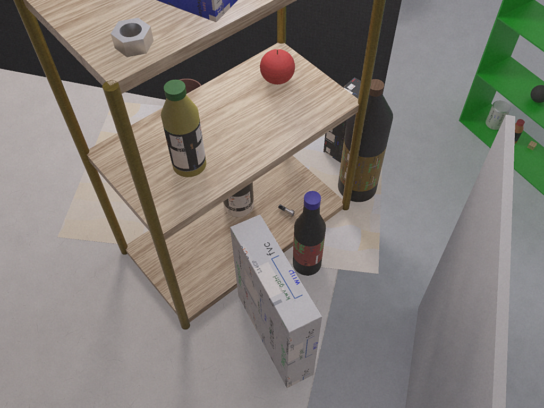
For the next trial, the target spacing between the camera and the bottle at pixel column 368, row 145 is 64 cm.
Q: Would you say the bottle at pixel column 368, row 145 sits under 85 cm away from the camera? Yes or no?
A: No.
